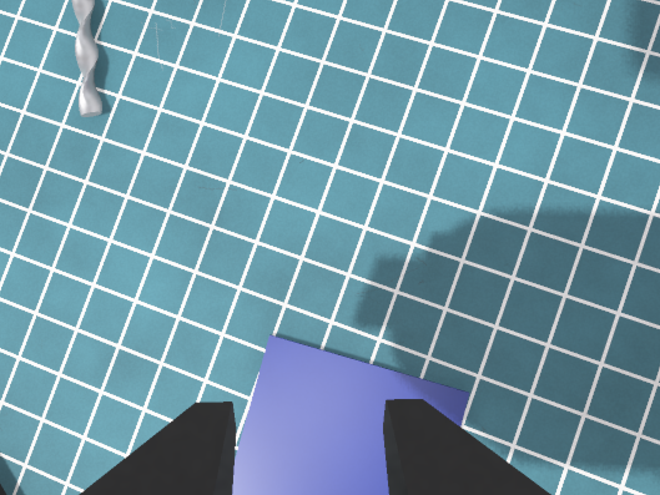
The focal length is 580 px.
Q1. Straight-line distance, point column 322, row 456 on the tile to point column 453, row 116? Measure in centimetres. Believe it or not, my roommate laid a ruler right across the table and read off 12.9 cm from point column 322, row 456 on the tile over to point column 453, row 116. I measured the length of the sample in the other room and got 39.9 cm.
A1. That's given as 12.9 cm.

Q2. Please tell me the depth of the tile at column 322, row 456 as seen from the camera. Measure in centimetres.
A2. The camera is 19.9 cm from the tile at column 322, row 456.

